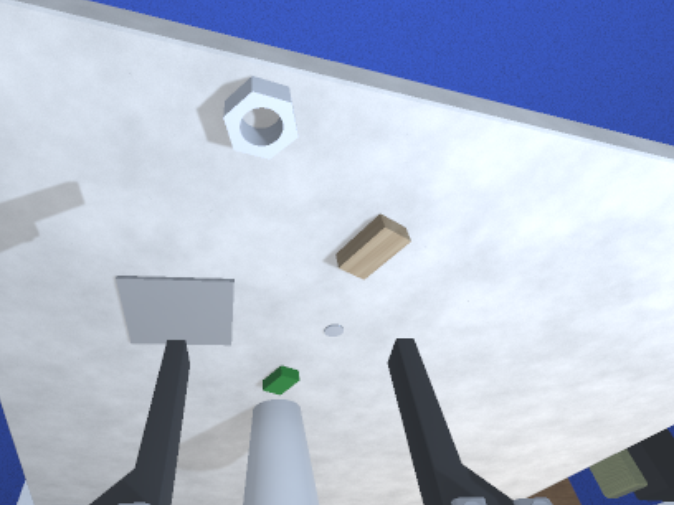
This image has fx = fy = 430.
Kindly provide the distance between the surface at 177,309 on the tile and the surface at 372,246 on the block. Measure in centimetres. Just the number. 18
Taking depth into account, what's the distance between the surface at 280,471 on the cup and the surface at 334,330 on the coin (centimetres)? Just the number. 16
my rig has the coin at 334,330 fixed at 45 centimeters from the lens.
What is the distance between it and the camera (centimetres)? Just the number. 45
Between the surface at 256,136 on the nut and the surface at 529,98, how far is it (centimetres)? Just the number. 125
